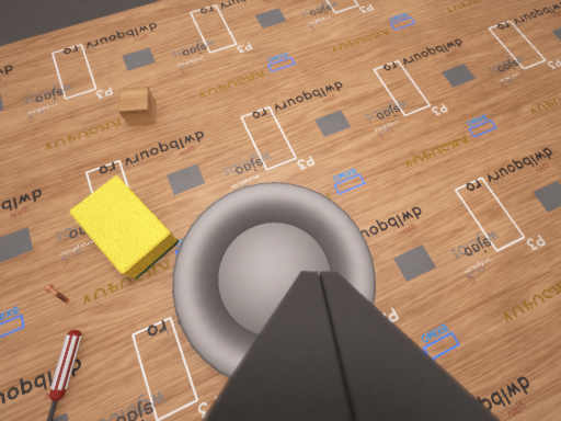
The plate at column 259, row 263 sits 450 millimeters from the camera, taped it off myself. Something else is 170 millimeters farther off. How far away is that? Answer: That would be 620 millimeters.
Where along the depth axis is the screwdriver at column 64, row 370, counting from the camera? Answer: 389 millimeters.
